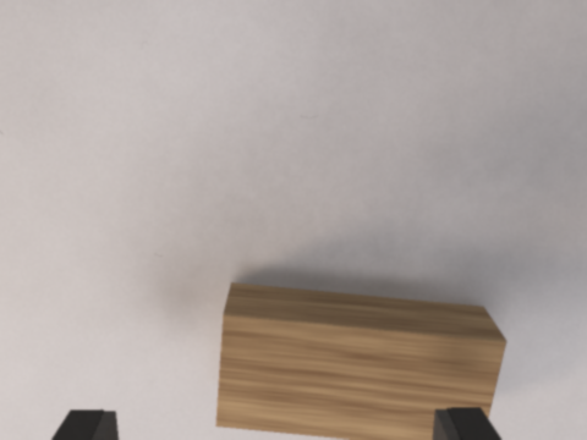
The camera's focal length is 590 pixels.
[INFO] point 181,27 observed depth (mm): 127
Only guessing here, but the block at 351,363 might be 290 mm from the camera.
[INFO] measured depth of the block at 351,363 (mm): 132
